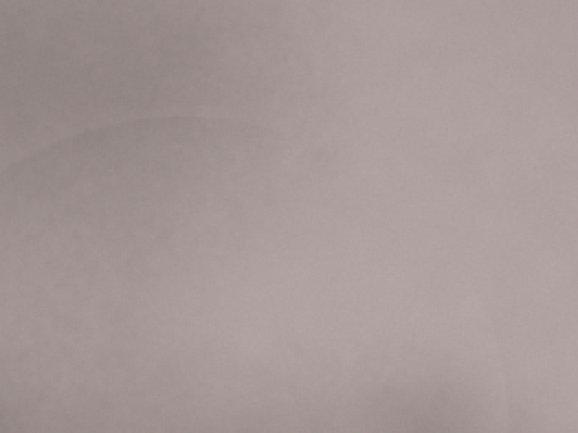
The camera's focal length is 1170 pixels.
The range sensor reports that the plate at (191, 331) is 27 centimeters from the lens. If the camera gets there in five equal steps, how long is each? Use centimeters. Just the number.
5.4
